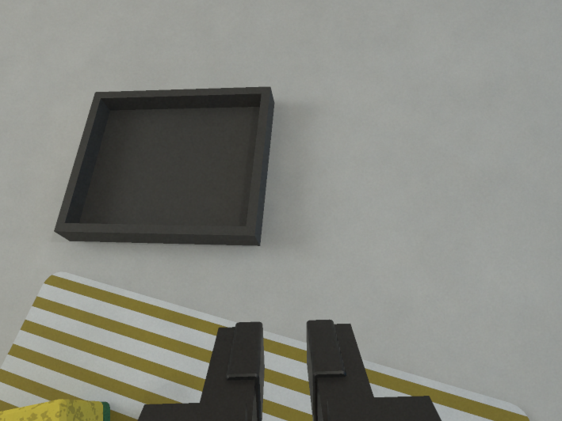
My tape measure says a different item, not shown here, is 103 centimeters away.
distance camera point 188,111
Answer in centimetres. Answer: 29.4
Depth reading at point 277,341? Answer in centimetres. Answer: 22.8
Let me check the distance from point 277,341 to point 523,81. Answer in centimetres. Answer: 20.8
